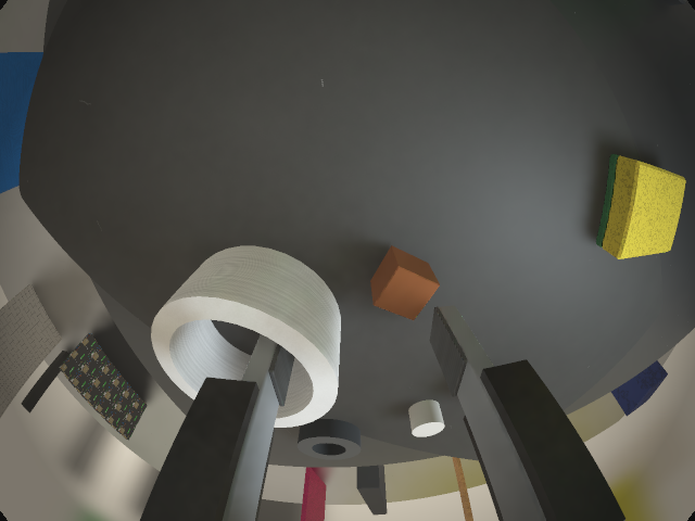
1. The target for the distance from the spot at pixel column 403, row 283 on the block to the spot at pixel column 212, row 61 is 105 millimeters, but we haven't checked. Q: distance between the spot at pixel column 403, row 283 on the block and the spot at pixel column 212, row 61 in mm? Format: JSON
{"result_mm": 141}
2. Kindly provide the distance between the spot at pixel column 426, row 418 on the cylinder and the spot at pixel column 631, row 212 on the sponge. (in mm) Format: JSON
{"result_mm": 208}
